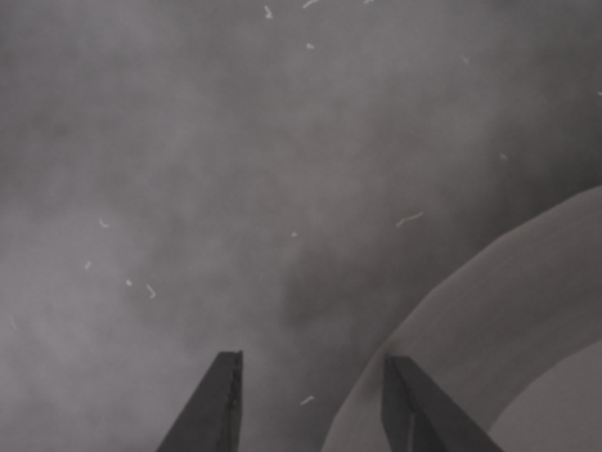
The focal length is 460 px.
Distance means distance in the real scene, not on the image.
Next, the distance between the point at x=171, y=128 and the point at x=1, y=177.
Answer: About 0.05 m.
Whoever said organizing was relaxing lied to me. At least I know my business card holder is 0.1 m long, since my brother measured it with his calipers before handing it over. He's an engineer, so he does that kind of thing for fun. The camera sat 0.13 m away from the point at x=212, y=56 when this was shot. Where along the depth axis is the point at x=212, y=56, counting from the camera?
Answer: 0.13 m.
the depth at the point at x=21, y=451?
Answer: About 0.15 m.
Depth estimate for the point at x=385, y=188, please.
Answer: About 0.14 m.
